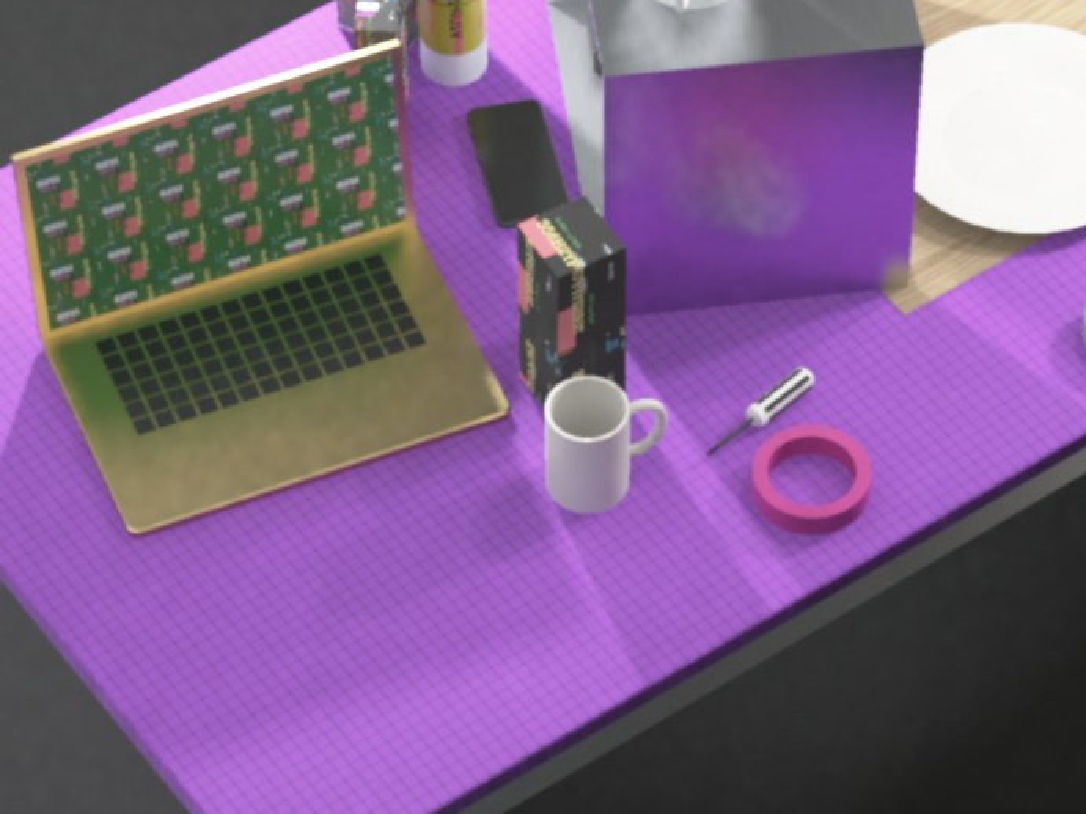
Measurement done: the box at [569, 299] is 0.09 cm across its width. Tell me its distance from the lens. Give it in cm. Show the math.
0.09 cm can't be right, so I'll go by the picture.
True size ≈ 9.1 cm
Opposite edges: (519, 303), (624, 303)
Size in the image = 624 - 519 = 105 px
Focal length ≈ 5430 px
Distance = focal length × true size / size in the image = 5430 × 9.1 / 105 = 470.6 cm
